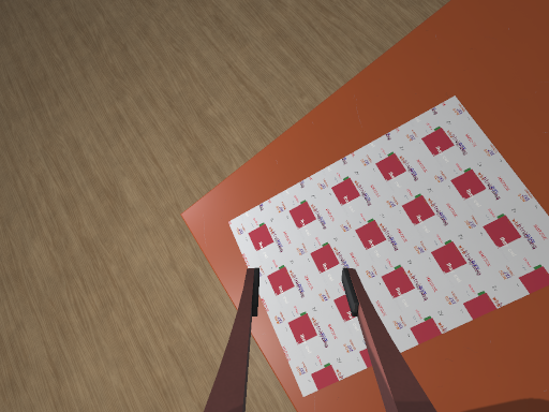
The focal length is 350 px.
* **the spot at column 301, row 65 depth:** 116.2 cm.
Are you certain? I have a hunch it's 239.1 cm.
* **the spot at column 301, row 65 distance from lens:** 116.2 cm.
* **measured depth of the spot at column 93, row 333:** 115.6 cm.
